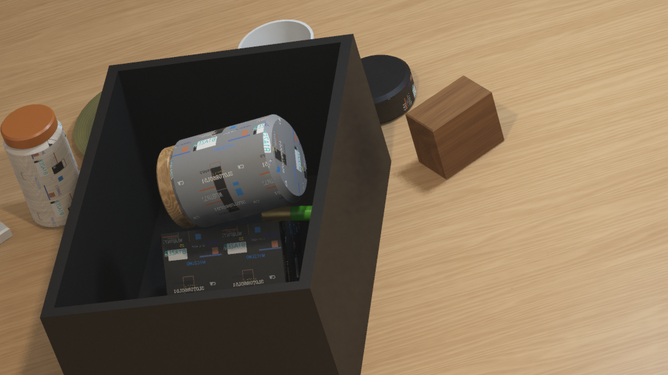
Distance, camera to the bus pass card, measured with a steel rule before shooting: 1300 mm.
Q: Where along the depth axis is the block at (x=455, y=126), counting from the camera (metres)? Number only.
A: 2.85
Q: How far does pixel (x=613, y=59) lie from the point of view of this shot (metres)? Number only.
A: 2.96
